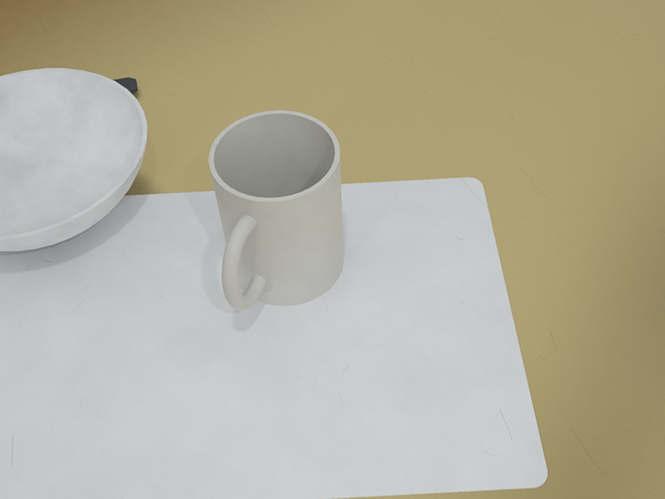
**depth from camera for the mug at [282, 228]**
about 473 millimeters

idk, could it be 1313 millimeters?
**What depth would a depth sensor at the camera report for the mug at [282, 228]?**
about 473 millimeters

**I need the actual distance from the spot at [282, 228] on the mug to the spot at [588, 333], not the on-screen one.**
about 210 millimeters

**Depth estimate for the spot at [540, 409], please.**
about 480 millimeters

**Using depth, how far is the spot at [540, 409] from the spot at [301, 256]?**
about 172 millimeters

